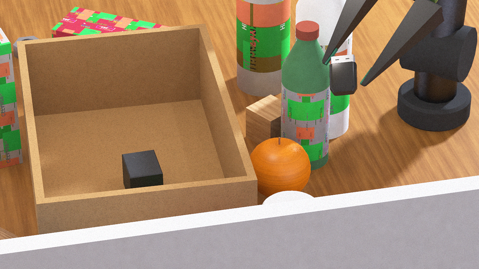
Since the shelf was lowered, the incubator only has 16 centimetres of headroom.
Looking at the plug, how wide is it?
My estimate is 3 centimetres.
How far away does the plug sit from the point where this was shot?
173 centimetres.
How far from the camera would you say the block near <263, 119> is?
I'd say 203 centimetres.
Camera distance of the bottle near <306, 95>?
194 centimetres or so.
